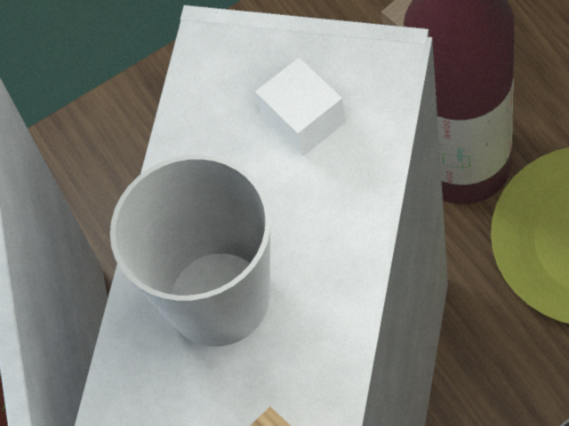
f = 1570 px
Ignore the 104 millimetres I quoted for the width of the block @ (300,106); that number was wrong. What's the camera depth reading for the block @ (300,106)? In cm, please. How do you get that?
Actual size ≈ 5.2 cm
Opposite edges: (273, 77), (329, 134)
Apparent size = sqrt((329 - 273)^2 + (134 - 77)^2) = 80 px
Depth = focal length * actual size / apparent size = 1570 * 5.2 / 80 = 102.0 cm
